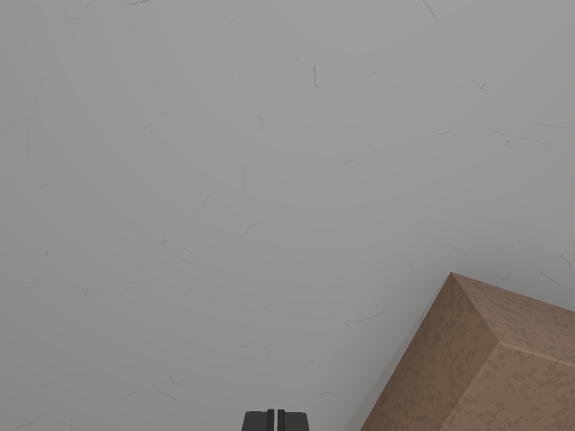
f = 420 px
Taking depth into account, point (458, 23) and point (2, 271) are 23cm apart.
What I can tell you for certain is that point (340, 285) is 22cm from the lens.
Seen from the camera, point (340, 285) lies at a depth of 22cm.
